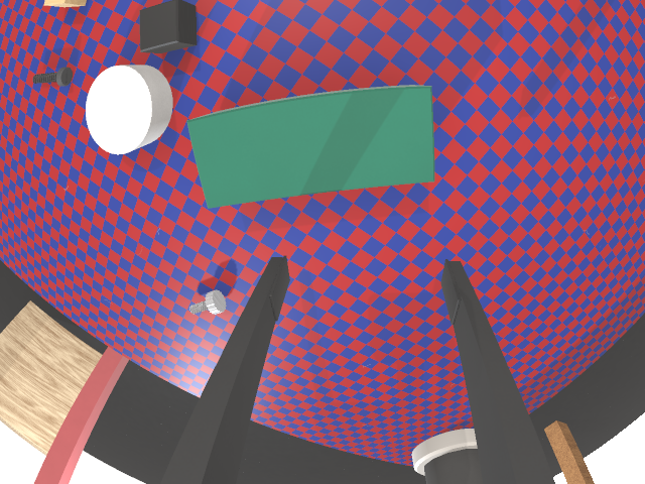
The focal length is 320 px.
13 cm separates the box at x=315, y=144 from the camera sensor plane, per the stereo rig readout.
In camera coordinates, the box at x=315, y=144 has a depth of 13 cm.
